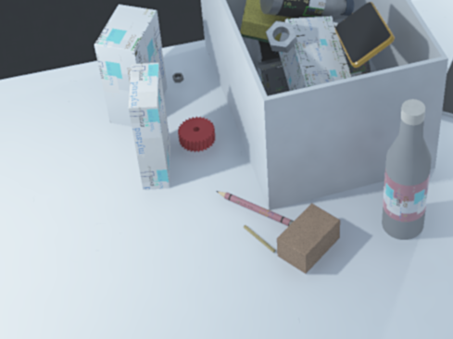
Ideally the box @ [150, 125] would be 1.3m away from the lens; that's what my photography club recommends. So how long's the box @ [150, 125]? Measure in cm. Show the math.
Distance from the camera ~ 145.5 cm
Edge pixels: (140, 64), (158, 188)
Apparent span = sqrt((158 - 140)**2 + (188 - 64)**2) = 125 px
Focal length ~ 1010 px
Actual span = distance from the camera * apparent span / focal length = 145.5 * 125 / 1010 = 18.0 cm
